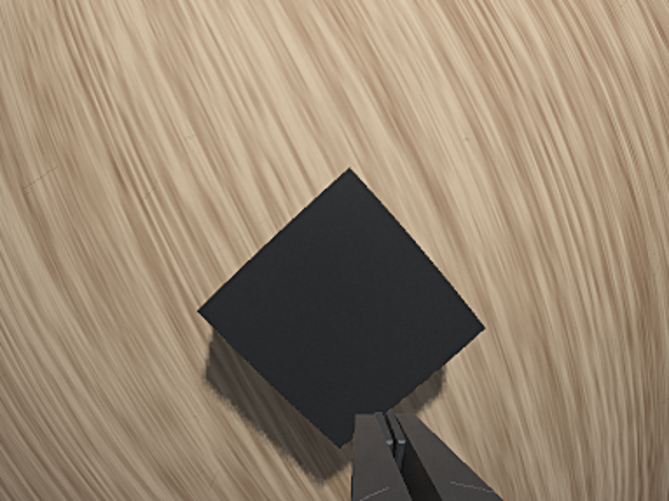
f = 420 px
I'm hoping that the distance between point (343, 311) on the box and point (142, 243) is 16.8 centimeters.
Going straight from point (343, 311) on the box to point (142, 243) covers 13.9 centimeters.
